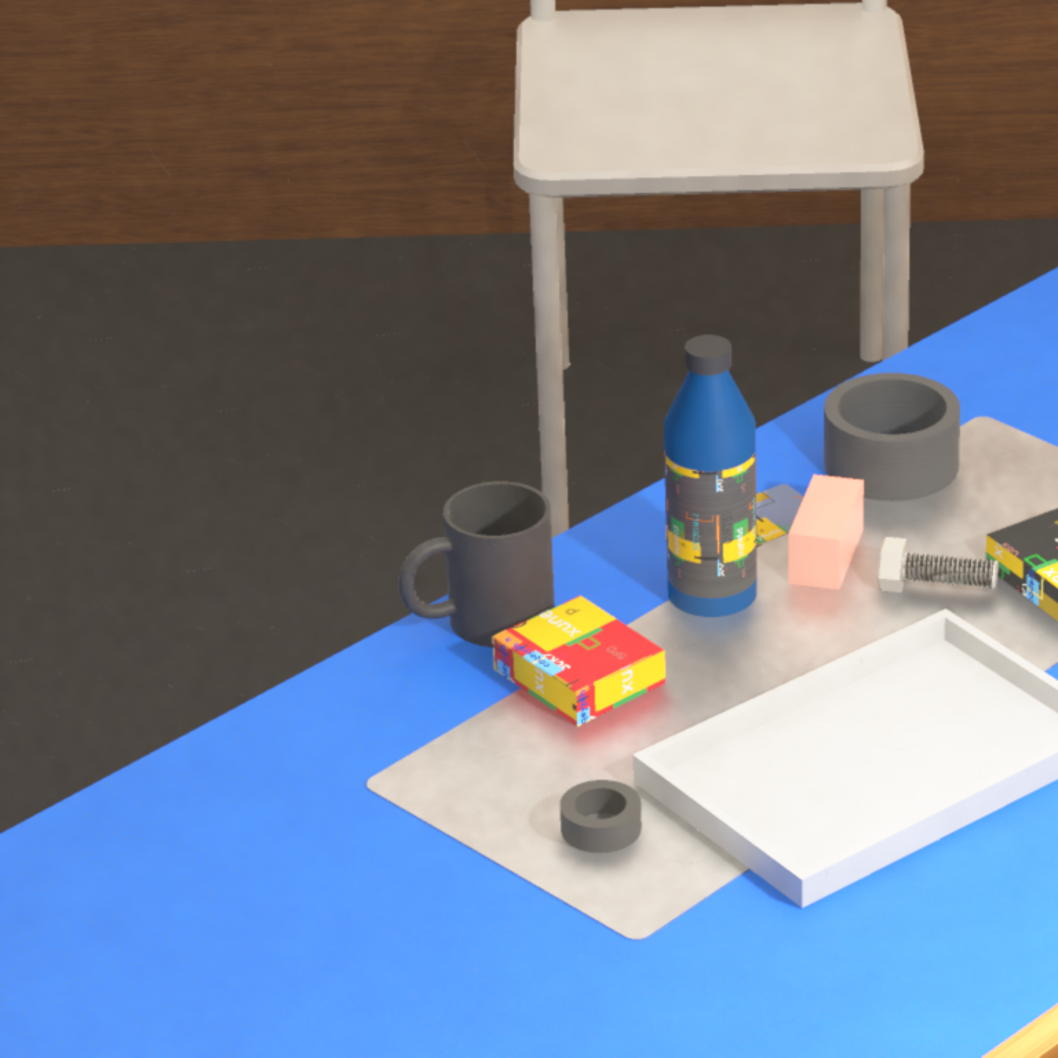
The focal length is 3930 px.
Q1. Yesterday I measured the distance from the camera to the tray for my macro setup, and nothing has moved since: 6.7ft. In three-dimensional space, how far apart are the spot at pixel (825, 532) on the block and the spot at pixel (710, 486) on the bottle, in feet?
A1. 0.3ft

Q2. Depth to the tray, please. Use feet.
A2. 6.7ft

